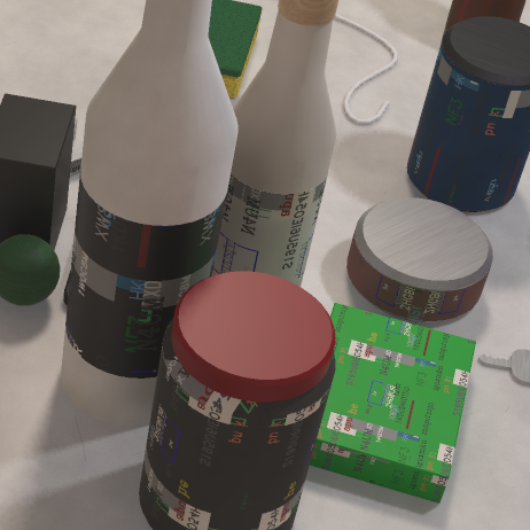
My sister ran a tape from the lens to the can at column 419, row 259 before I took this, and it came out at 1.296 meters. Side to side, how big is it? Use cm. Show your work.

Depth = 129.6 cm (given)
Edge pixels: (352, 237), (485, 282)
Apparent size = sqrt((485 - 352)^2 + (282 - 237)^2) = 140 px
Focal length ≈ 1540 px
True size = depth * apparent size / focal length = 129.6 * 140 / 1540 = 11.8 cm
